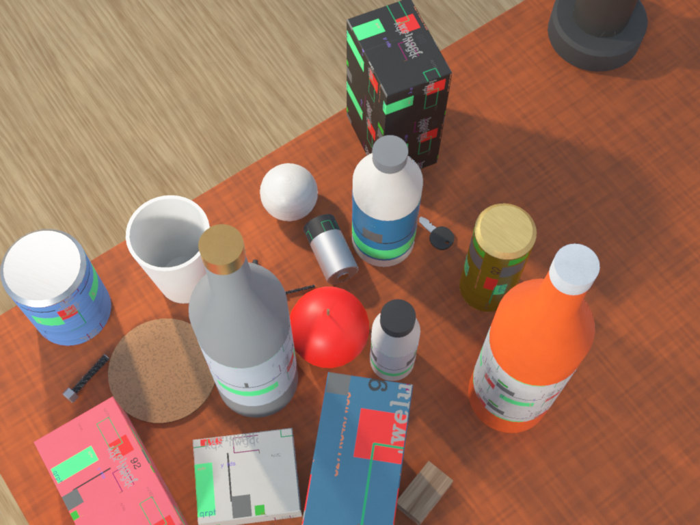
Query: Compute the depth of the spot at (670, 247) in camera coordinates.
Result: about 99.6 centimetres
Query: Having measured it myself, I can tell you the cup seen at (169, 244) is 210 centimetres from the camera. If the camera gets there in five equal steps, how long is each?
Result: 42 centimetres
